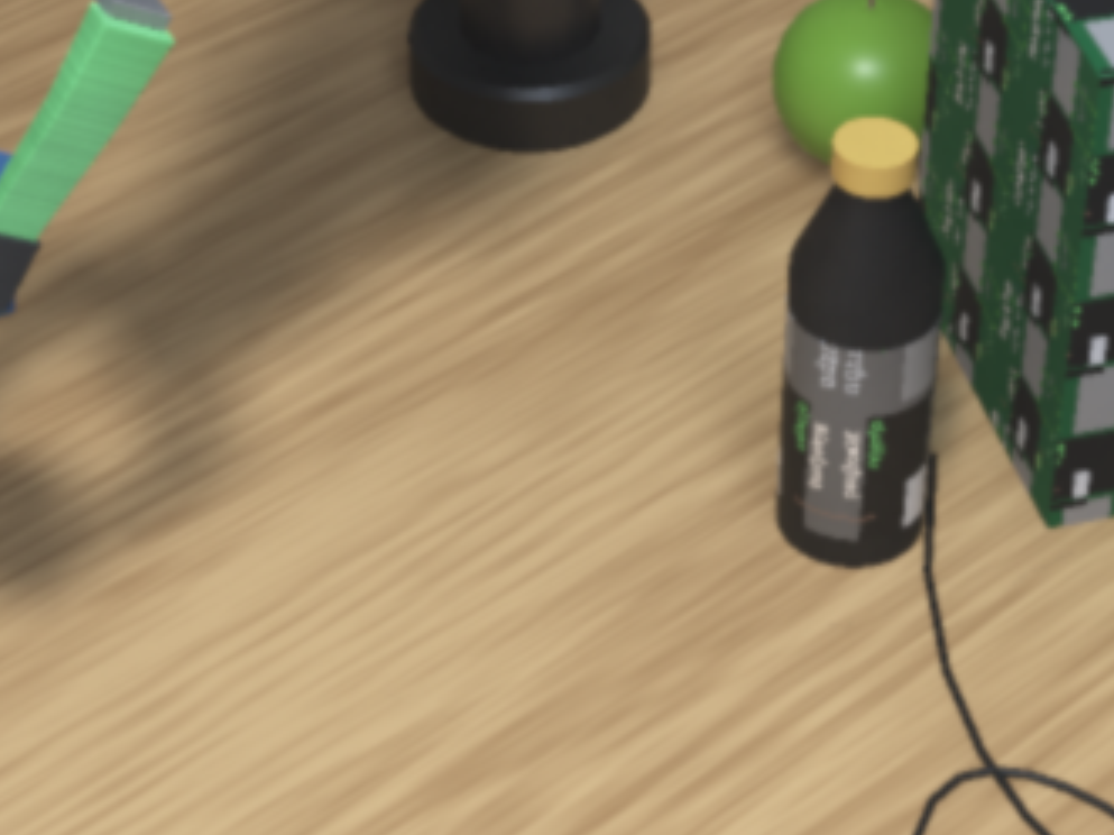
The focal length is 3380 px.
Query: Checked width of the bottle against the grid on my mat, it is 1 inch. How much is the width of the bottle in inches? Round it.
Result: 1 inch
